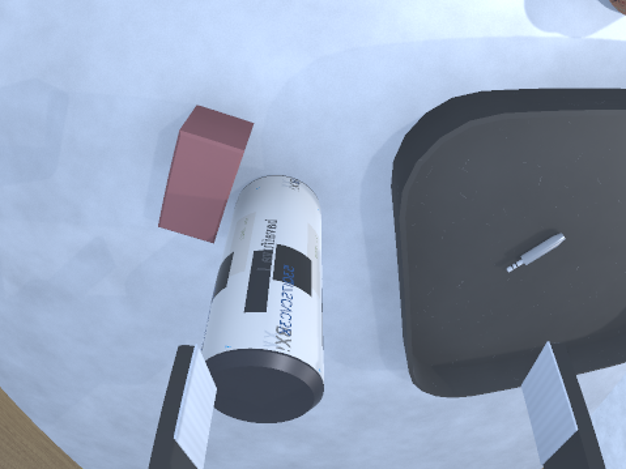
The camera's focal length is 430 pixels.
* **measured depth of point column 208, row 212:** 22.5 centimetres.
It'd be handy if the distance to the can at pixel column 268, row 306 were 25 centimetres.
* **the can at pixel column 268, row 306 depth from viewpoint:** 16.8 centimetres.
